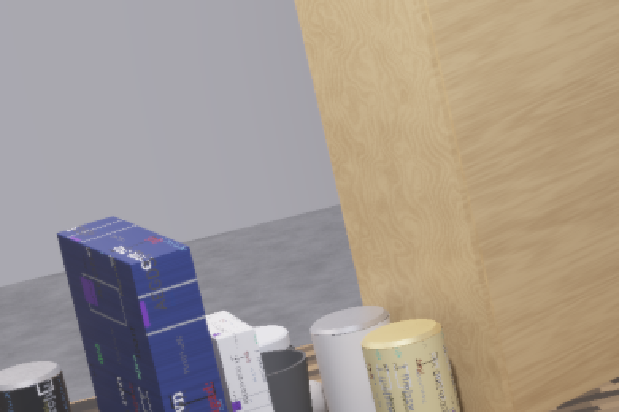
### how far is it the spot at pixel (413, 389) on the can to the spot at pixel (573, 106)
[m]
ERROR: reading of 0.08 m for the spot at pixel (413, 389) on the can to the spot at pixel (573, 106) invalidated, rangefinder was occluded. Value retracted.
Just about 0.31 m.

